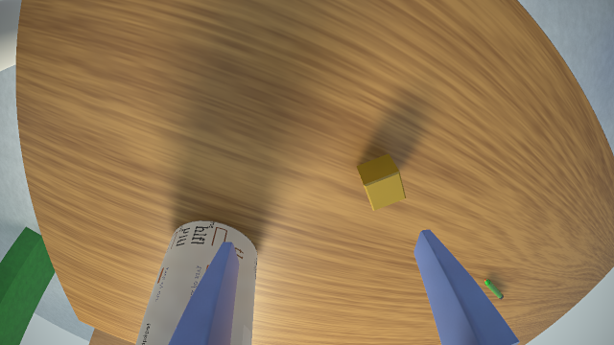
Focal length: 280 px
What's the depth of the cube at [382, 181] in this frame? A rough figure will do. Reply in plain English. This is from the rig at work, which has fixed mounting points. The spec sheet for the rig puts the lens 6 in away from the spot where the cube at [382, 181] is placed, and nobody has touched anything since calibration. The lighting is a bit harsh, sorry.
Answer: The distance between the lens and the cube at [382, 181] is 6 in.
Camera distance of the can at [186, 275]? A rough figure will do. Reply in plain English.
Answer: The z-distance from the camera to the can at [186, 275] is 6 in.
